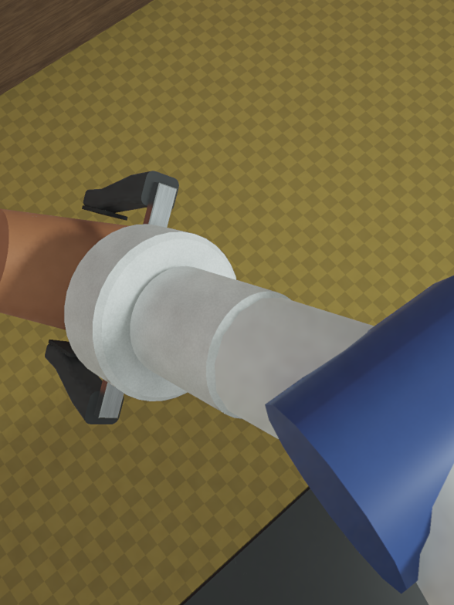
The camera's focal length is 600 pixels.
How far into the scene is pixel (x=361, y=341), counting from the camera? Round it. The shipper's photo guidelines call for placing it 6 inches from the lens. 7 inches.
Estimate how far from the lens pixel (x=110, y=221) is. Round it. 67 inches.
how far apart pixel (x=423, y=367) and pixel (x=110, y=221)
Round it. 63 inches.
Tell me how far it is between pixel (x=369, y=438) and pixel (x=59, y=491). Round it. 57 inches.
